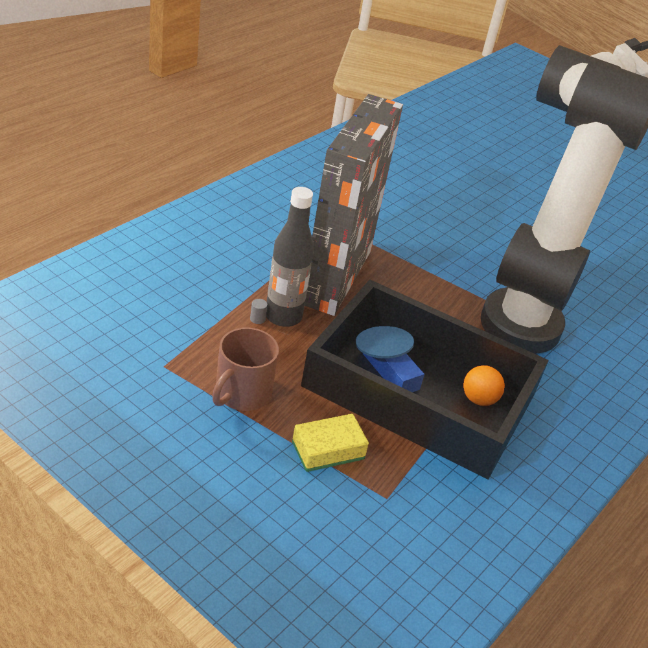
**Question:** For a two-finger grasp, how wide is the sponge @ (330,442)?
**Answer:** ~0.06 m

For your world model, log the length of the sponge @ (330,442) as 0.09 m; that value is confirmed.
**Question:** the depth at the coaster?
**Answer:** ~1.33 m

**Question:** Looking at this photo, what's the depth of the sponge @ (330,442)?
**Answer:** ~1.19 m

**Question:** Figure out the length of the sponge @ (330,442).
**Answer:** 0.09 m

